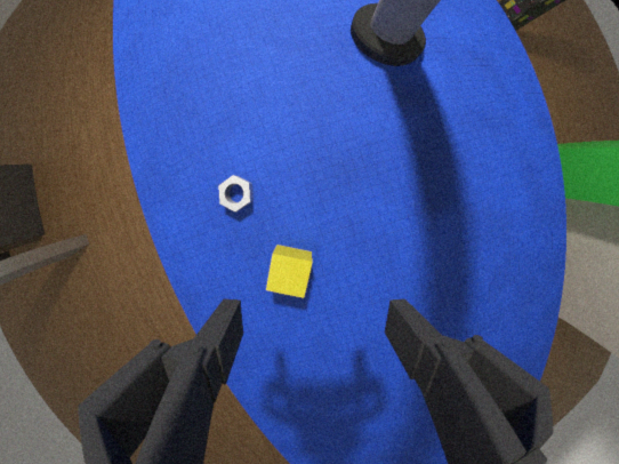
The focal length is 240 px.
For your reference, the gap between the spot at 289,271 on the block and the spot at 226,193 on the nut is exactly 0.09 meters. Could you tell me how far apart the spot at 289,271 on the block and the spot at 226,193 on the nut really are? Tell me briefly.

0.09 meters, as you mentioned.

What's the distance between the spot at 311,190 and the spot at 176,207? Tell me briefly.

Straight line: 0.14 meters.

